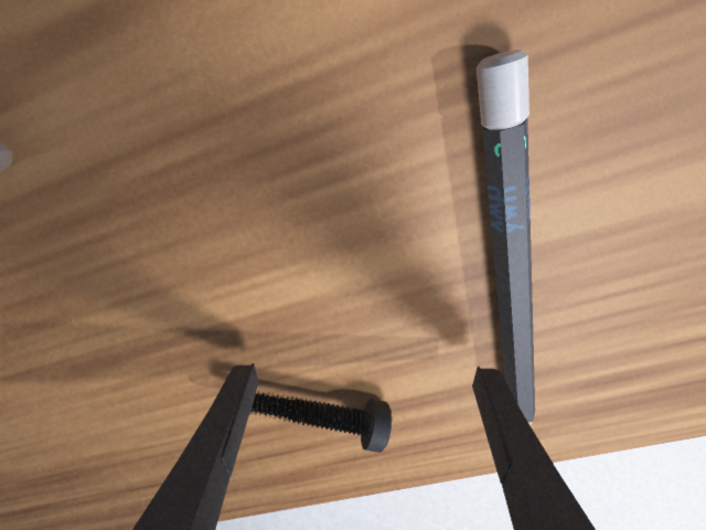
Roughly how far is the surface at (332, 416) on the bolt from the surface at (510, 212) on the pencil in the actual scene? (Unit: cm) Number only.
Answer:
7.8
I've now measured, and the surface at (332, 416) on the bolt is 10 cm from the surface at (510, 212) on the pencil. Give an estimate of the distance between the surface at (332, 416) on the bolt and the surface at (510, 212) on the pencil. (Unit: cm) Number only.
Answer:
10
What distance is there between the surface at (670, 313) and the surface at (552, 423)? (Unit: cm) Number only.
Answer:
6.8
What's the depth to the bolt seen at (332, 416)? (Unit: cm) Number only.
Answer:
14.2
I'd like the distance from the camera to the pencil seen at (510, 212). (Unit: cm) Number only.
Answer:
9.8
